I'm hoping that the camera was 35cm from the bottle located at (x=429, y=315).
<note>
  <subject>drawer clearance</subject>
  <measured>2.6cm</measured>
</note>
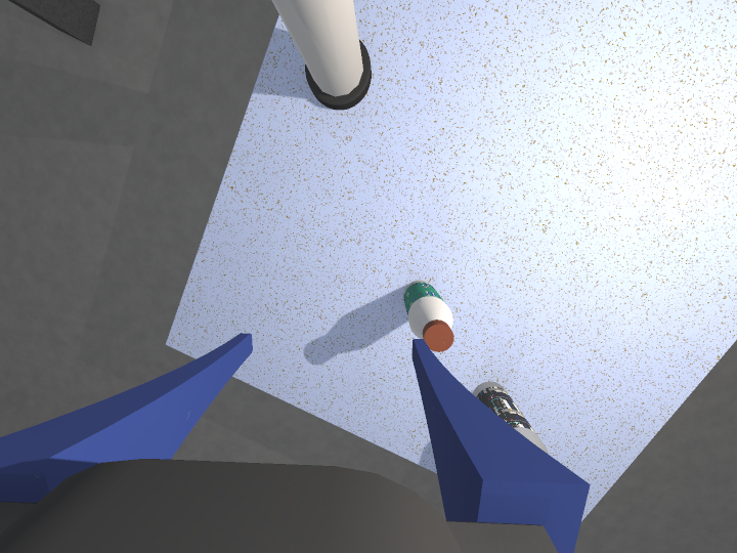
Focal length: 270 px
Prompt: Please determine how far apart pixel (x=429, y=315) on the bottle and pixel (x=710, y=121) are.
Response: 47.2cm

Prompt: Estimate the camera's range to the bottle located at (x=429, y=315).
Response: 29.4cm

